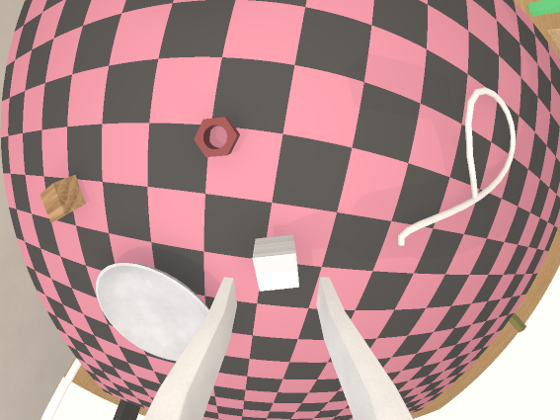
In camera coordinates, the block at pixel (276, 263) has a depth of 15 cm.
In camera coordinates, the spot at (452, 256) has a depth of 19 cm.
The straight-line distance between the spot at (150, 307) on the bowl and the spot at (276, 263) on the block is 16 cm.
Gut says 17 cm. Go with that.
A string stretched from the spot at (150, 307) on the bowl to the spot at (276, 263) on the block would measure 16 cm.
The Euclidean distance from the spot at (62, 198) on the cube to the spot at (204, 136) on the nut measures 15 cm.
